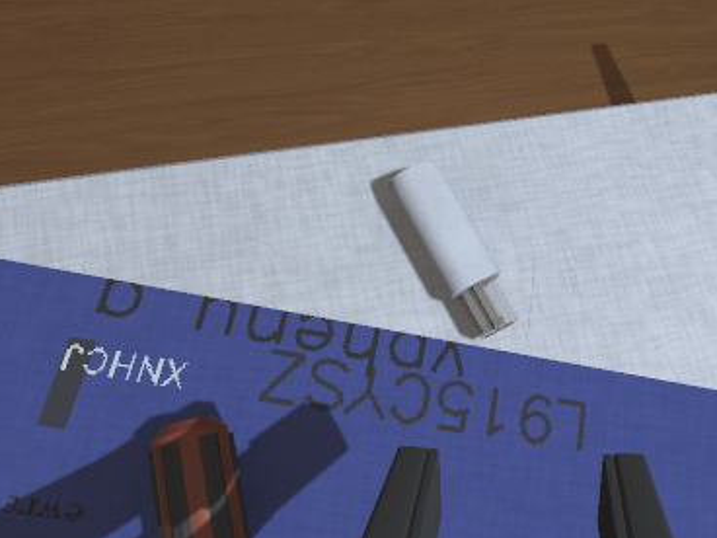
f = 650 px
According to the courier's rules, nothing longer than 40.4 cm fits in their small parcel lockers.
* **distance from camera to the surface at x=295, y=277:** 20.4 cm
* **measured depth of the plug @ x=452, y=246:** 19.2 cm
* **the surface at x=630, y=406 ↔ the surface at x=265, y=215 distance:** 12.7 cm
